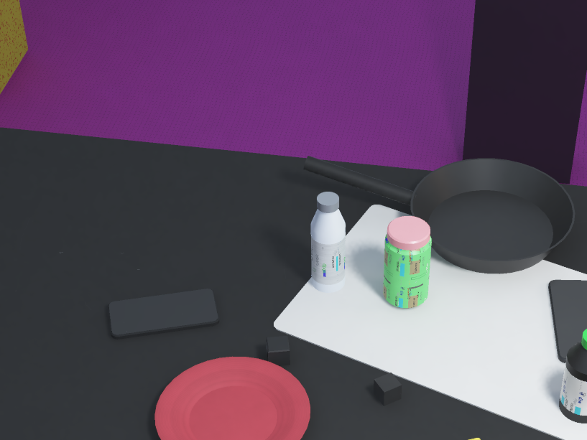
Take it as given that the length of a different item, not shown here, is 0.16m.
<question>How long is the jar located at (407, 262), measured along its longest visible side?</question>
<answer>~0.13m</answer>
